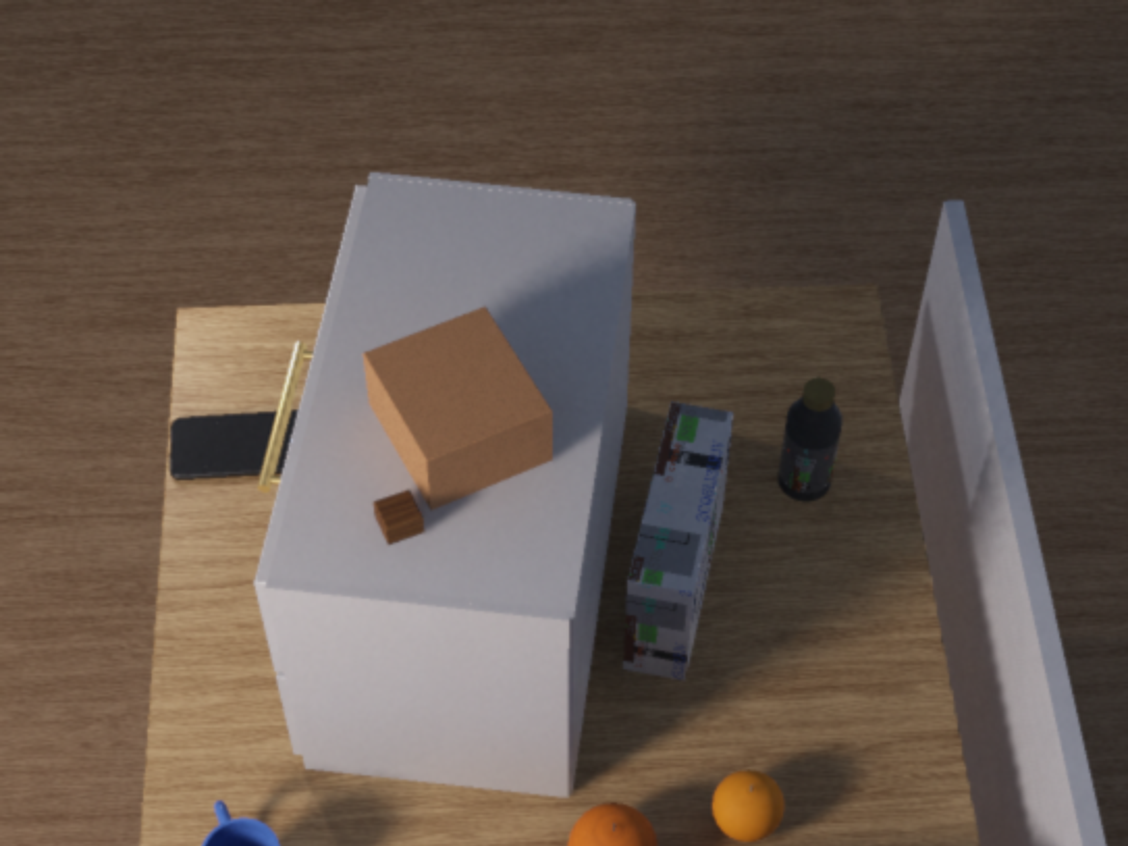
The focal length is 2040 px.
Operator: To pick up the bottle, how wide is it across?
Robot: 0.05 metres.
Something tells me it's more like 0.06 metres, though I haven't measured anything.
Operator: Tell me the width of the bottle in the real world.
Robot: 0.05 metres.
